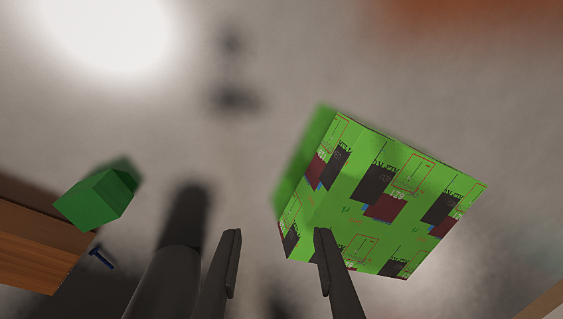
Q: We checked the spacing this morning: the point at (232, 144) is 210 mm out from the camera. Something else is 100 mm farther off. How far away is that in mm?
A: 310
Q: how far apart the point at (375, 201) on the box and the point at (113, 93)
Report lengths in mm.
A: 232
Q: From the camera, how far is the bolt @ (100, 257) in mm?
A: 228
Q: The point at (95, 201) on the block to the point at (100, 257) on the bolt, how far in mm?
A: 93
